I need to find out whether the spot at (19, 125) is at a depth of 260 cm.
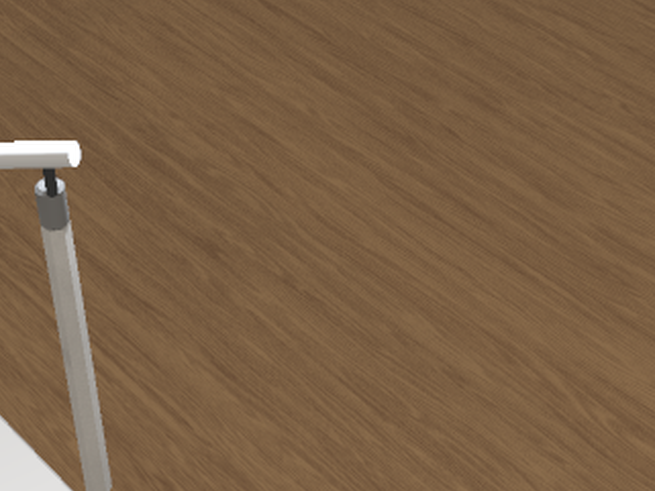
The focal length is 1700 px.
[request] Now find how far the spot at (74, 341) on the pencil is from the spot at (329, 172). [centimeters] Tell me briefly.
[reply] ~177 cm
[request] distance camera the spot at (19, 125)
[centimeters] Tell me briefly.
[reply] Estimated at 233.8 cm.
